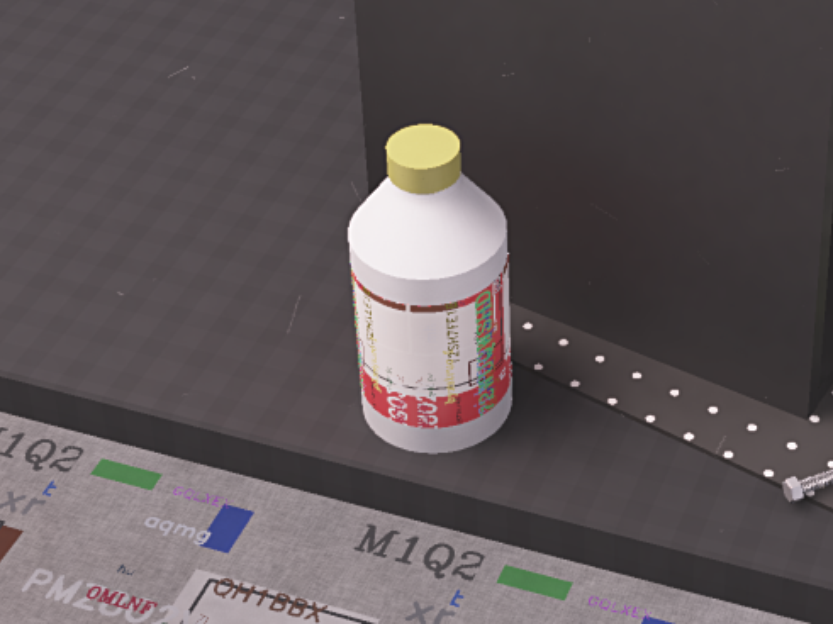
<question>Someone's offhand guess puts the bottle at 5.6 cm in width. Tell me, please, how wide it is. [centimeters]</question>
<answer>approx. 6.4 cm</answer>
